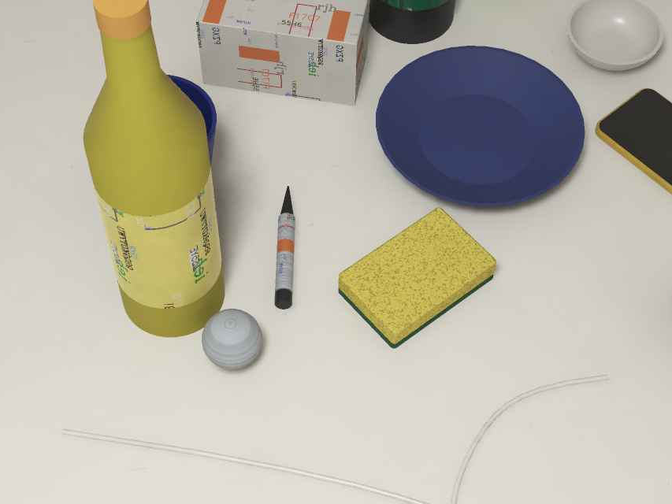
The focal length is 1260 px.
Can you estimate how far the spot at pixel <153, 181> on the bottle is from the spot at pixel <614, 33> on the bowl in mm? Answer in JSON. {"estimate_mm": 497}
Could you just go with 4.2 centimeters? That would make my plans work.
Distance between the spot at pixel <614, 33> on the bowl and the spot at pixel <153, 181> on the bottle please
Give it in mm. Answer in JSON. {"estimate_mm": 497}
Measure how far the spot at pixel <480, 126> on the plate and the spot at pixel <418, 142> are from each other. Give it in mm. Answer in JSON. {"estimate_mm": 53}
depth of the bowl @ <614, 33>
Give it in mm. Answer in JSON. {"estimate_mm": 1083}
